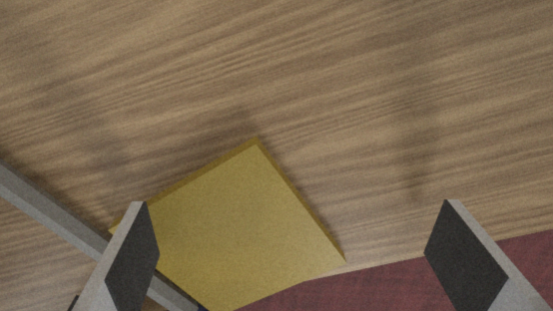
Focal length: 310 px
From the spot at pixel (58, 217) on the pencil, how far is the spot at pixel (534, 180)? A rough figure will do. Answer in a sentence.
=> A straight line from the spot at pixel (58, 217) on the pencil to the spot at pixel (534, 180) would be 16 cm long.
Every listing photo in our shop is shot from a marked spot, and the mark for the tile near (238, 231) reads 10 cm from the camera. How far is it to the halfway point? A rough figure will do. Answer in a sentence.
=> That would be 5 cm.
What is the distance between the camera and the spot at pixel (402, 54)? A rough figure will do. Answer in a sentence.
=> In camera coordinates, the spot at pixel (402, 54) has a depth of 8 cm.
